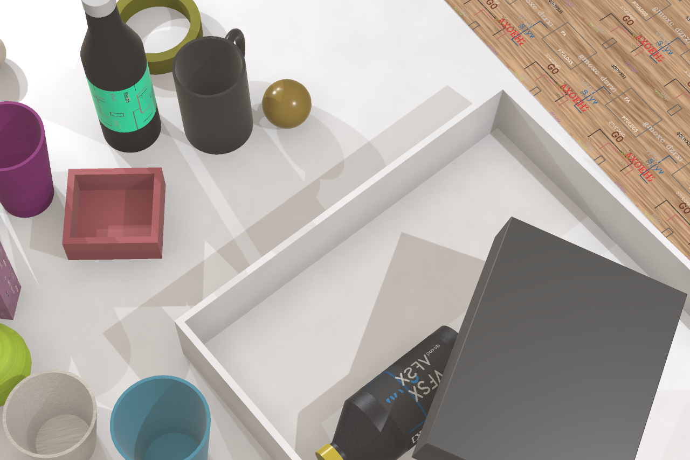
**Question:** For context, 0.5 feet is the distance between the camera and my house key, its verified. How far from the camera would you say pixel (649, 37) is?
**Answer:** 8.7 feet

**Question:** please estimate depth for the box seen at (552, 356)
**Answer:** 4.4 feet

